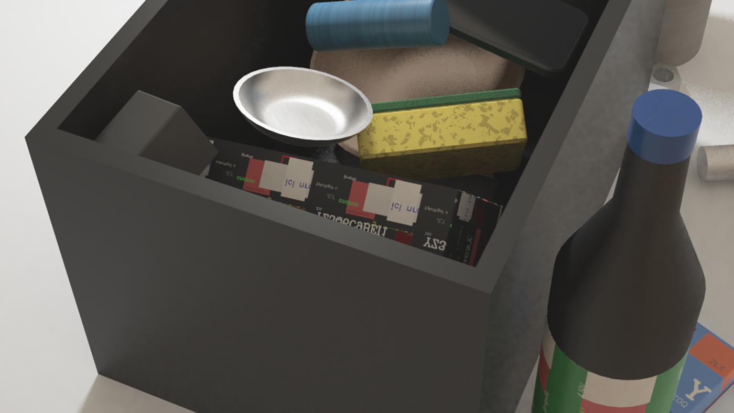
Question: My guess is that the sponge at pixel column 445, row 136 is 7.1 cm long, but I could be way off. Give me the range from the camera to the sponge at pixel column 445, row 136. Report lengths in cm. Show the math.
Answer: Real span: about 10.1 cm
Edges: (358, 145), (525, 128)
Span in the image = sqrt((525 - 358)^2 + (145 - 128)^2) = 168 px
Focal length: about 1240 px
Depth = focal length * real span / span in the image = 1240 * 10.1 / 168 = 74.5 cm
